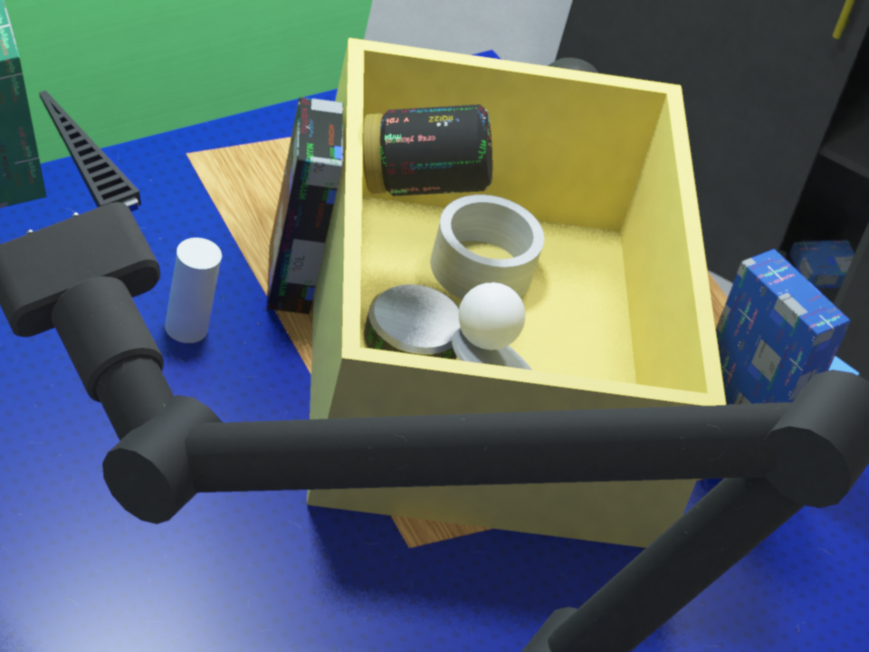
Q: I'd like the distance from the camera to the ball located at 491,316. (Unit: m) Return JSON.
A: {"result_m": 1.99}
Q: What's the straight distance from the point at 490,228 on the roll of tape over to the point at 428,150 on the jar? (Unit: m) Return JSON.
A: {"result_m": 0.21}
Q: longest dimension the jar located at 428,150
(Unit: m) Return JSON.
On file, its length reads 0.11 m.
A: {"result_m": 0.11}
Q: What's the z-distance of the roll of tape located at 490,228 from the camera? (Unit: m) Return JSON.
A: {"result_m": 2.23}
